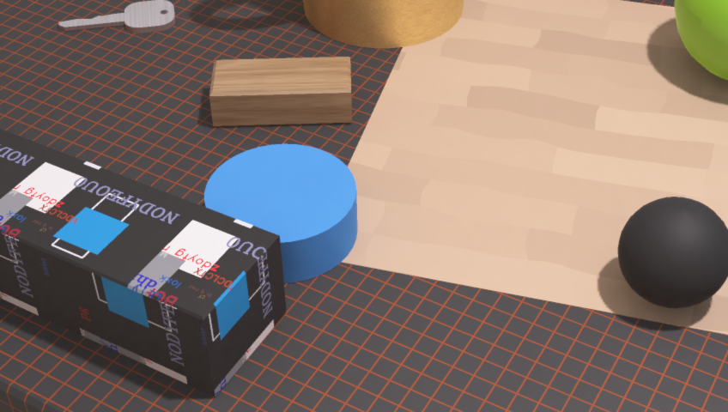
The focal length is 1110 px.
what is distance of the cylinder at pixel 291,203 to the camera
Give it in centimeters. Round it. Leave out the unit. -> 42
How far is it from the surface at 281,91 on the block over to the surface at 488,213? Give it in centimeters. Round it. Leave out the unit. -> 11
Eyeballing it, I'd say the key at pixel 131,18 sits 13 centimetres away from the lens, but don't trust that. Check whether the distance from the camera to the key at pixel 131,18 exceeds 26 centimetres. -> Yes
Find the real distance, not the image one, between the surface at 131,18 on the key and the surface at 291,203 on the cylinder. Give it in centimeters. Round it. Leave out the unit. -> 19
